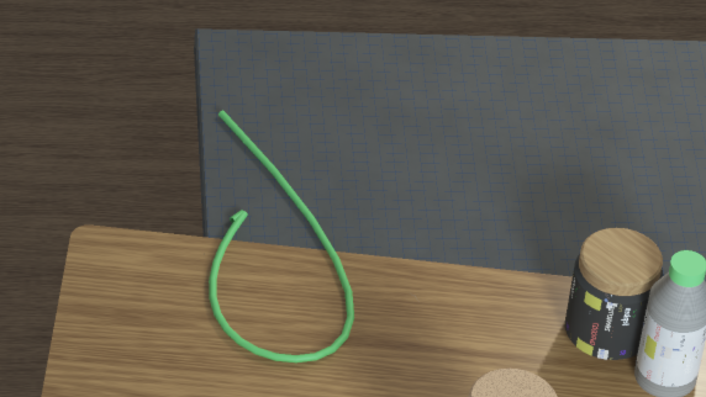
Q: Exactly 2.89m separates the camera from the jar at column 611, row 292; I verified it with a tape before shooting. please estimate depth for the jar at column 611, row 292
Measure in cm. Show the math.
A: Distance from the camera ~ 289.0 cm (your figure)
No estimate is needed, so the answer is 289.0 cm.
